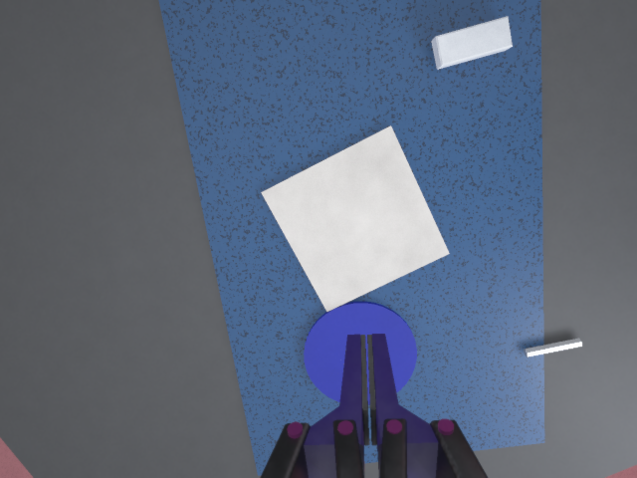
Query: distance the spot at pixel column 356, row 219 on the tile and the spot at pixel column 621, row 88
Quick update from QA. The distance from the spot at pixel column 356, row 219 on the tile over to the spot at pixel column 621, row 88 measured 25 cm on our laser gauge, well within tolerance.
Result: 25 cm.
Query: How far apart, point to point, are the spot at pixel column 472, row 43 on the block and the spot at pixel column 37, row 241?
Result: 41.1 cm.
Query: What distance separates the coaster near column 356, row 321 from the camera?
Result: 37.6 cm.
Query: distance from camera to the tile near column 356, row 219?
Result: 35.5 cm.
